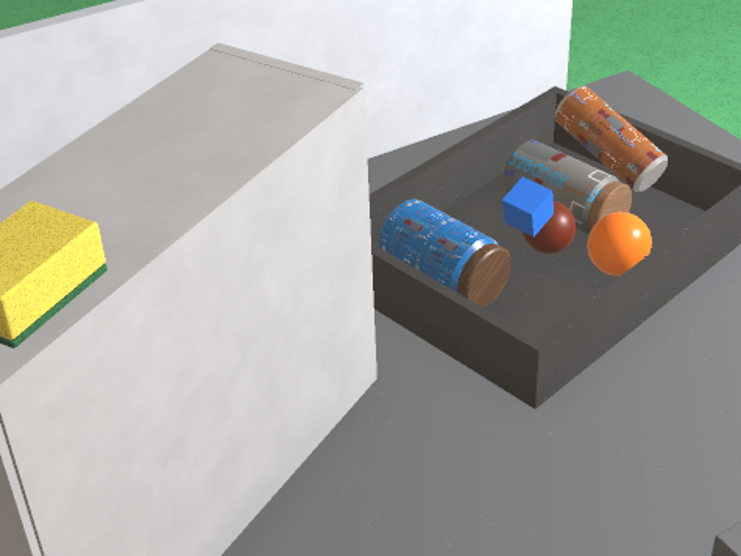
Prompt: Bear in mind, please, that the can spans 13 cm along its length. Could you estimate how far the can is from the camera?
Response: 124.5 cm

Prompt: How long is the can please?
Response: 13 cm

